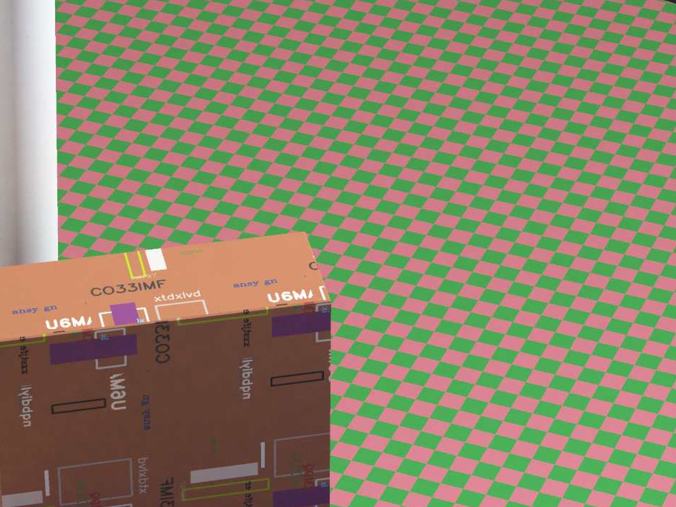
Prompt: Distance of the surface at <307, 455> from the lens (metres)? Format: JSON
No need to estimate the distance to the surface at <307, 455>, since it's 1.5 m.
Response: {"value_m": 1.5}

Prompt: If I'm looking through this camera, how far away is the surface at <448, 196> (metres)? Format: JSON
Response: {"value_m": 3}

